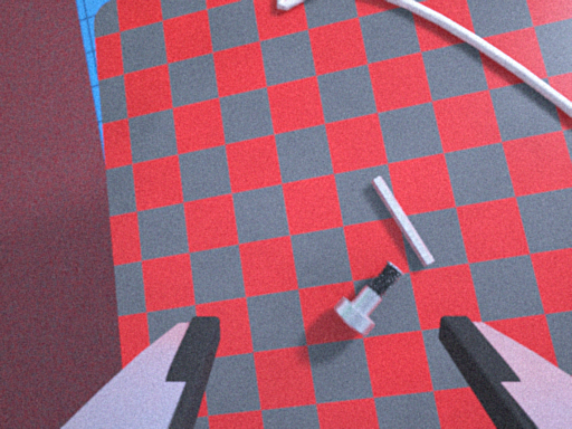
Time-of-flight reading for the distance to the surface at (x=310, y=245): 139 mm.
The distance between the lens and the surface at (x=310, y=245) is 139 mm.
